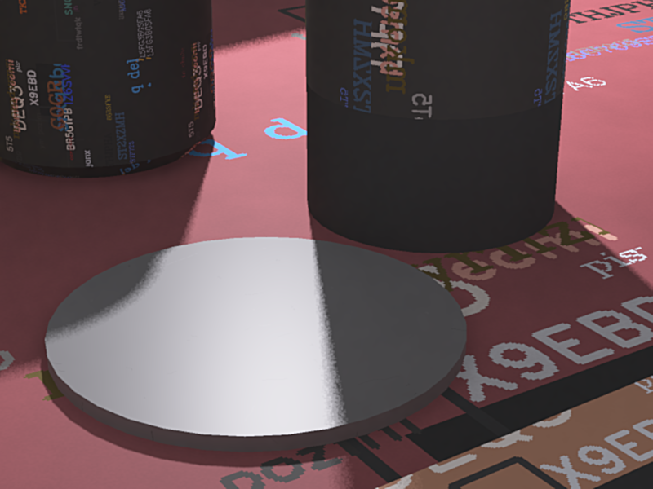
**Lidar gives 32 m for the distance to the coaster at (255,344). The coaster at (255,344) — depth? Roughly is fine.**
It looks closer to 32 centimeters, so I'd double-check that 32 m.

